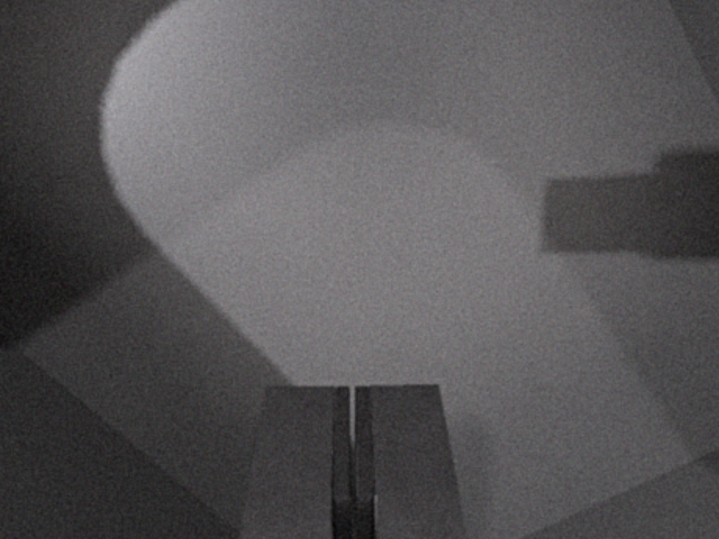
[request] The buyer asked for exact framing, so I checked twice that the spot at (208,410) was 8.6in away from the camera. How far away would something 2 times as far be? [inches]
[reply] 17.2in
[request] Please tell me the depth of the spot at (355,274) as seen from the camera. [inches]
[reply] 7.6in
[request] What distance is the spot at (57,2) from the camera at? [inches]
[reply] 6.1in
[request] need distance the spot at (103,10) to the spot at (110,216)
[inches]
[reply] 2.1in
